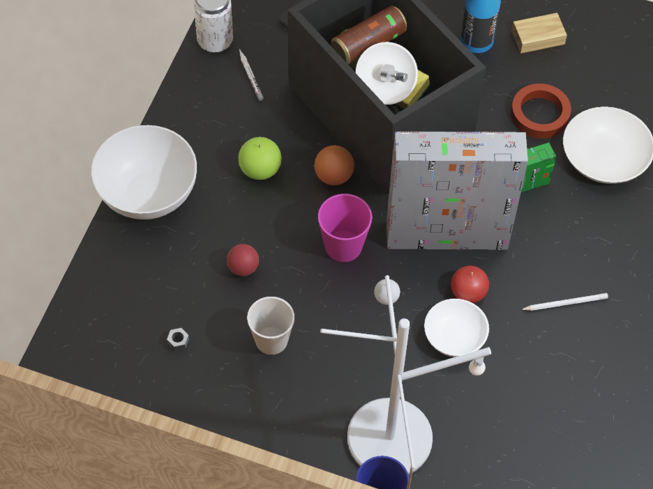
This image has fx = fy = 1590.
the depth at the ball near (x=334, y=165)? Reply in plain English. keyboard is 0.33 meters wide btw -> The camera sees the ball near (x=334, y=165) at a depth of 2.8 meters.
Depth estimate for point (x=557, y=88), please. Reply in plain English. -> Relative to the camera, point (x=557, y=88) sits at a depth of 2.94 meters.
